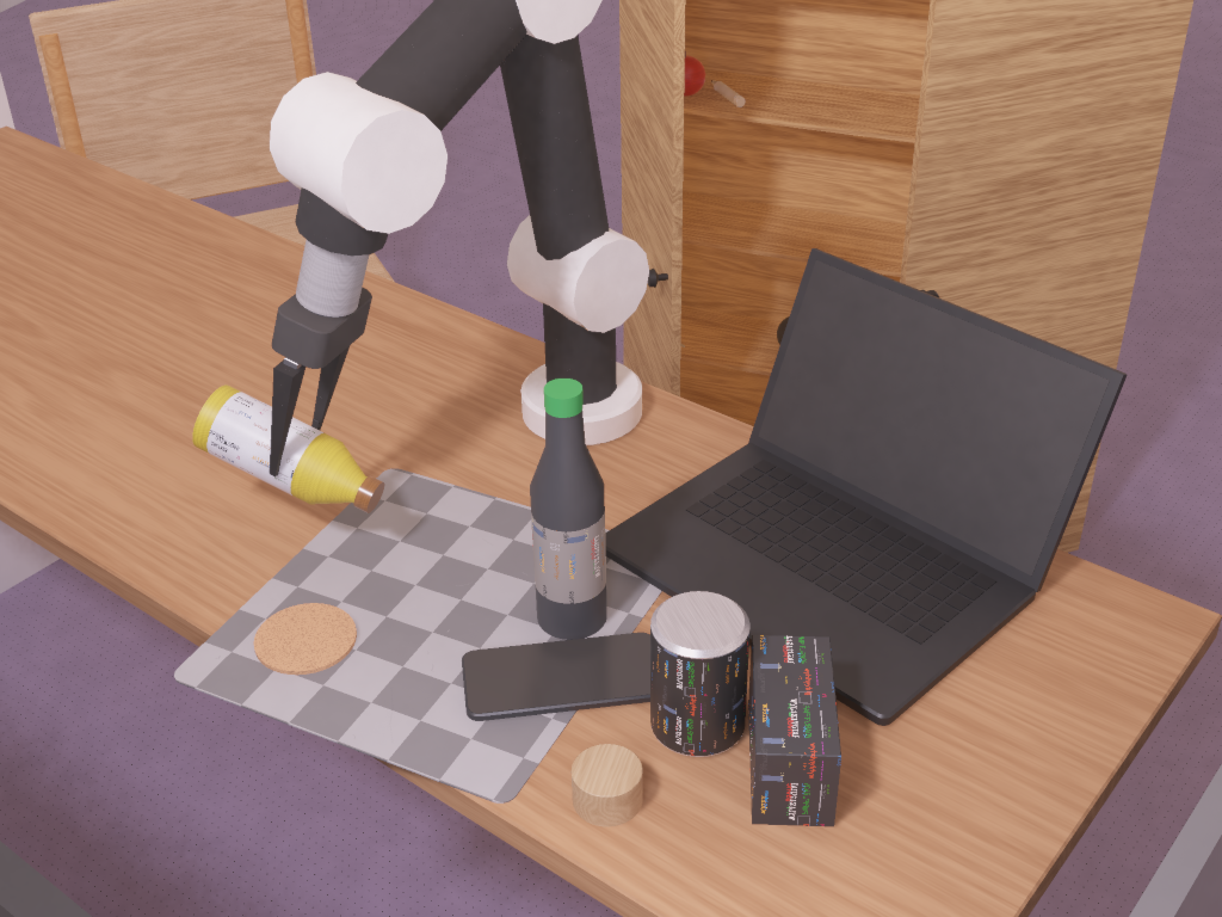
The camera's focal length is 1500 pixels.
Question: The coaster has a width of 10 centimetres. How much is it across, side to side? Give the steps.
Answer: Physical size = 10.0 cm (from the question)
There's nothing to calculate: the width is 10.0 cm.
